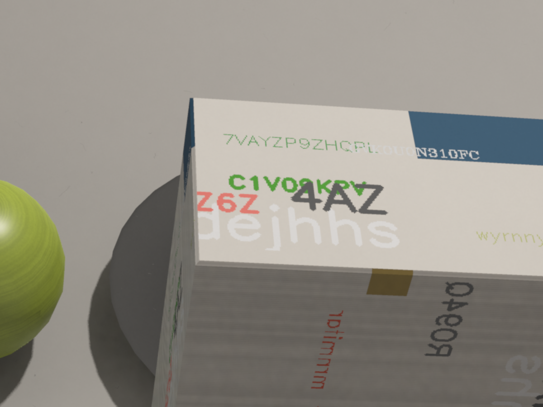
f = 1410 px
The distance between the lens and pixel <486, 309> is 31.7 cm.
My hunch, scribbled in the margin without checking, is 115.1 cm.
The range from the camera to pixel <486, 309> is 31.7 cm.
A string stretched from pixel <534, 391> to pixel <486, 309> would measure 3.5 cm.
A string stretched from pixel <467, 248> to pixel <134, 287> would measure 34.5 cm.
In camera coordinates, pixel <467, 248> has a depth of 31.5 cm.
